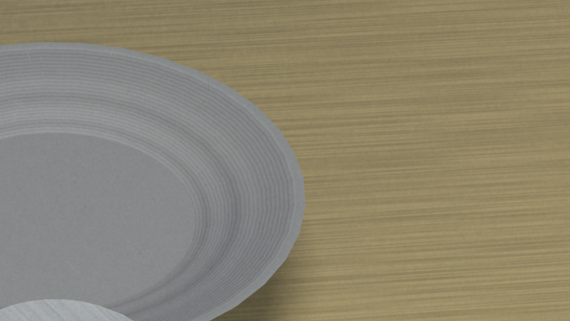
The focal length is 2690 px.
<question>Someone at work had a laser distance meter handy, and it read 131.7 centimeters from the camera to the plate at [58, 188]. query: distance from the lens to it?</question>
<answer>It's 131.7 centimeters, as stated.</answer>
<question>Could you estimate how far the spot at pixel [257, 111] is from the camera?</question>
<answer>That's 134.5 centimeters.</answer>
